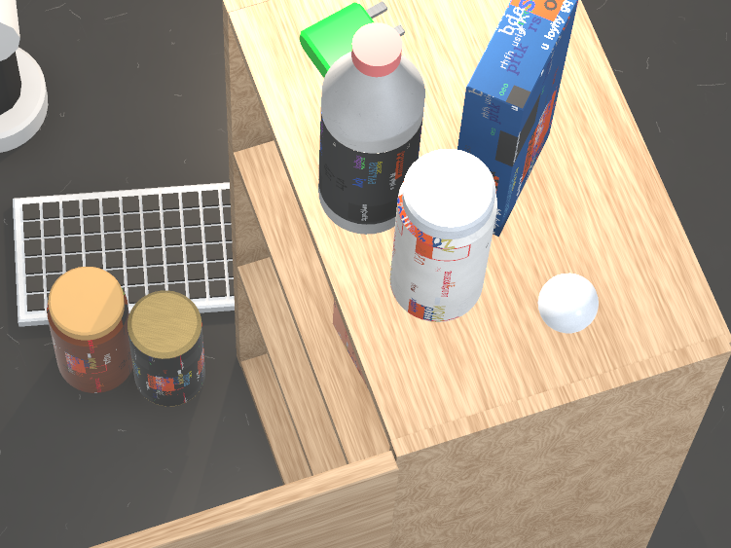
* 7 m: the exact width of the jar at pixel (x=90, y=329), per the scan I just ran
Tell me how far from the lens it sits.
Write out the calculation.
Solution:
7 m can't be right, so I'll go by the picture.
Actual size ≈ 6.7 cm
Endpoints: (51, 336), (126, 323)
Size in pixels = sqrt((126 - 51)^2 + (336 - 323)^2) = 76 px
Focal length ≈ 2430 px
Depth = focal length * actual size / size in pixels = 2430 * 6.7 / 76 = 214.2 cm
